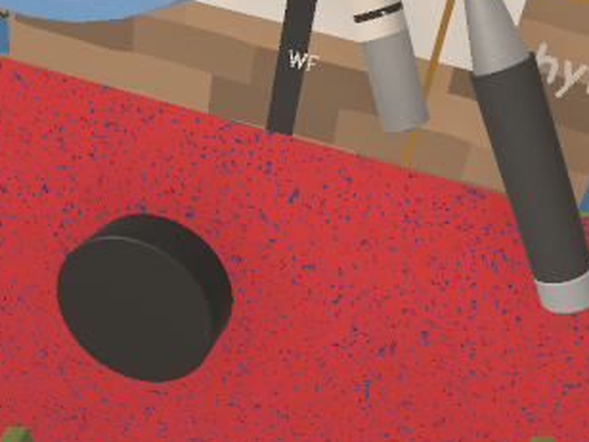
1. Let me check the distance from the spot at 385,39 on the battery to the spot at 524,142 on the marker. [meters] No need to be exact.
About 0.05 m
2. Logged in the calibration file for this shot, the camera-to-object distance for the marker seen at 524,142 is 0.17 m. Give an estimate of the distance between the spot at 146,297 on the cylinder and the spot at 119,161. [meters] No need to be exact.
About 0.05 m
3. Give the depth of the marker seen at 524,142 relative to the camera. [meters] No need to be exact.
0.17 m
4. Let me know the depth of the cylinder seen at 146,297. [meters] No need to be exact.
About 0.23 m
